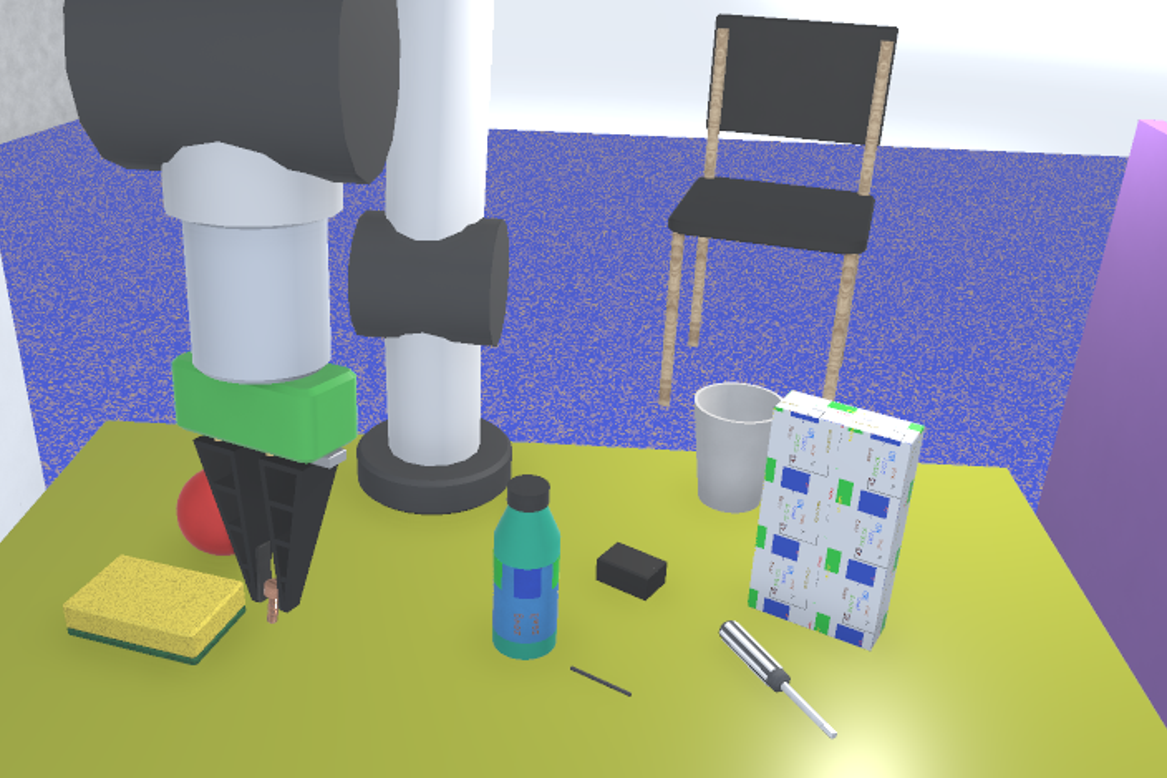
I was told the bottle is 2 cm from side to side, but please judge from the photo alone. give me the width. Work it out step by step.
Depth ≈ 81.2 cm
Endpoints: (495, 566), (559, 568)
Span in the image = sqrt((559 - 495)^2 + (568 - 566)^2) = 64 px
Focal length ≈ 1150 px
Physical span = depth * span in the image / focal length = 81.2 * 64 / 1150 = 4.5 cm
